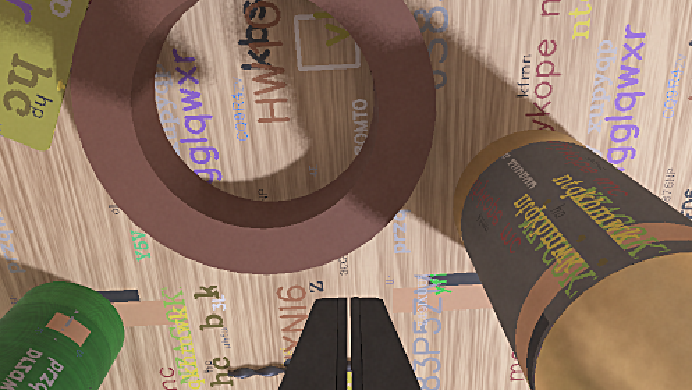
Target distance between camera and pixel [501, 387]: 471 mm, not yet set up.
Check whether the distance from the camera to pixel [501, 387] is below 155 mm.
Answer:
no
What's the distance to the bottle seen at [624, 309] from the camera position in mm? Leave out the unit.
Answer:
103
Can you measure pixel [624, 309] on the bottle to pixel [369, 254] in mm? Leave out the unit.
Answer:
121
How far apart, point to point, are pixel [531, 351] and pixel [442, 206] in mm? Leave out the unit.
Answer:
91
